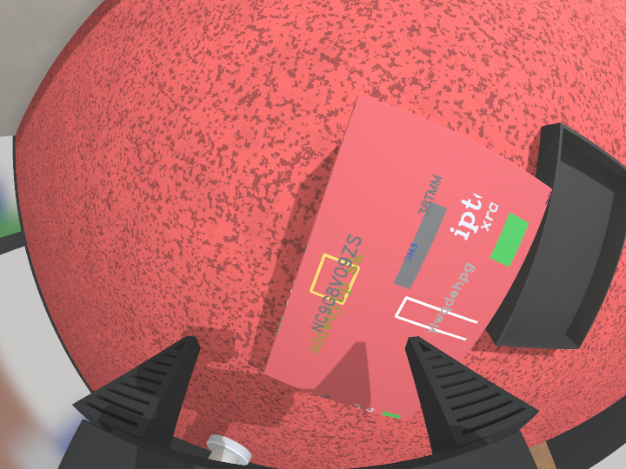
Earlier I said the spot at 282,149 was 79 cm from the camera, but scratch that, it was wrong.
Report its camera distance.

20 cm.

